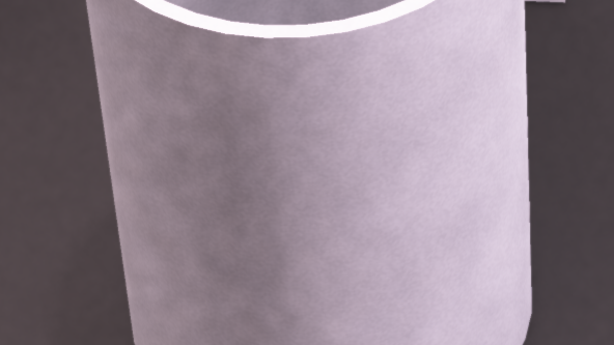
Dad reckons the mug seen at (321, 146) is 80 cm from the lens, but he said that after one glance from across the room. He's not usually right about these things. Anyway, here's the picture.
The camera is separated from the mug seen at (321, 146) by 59.2 cm.
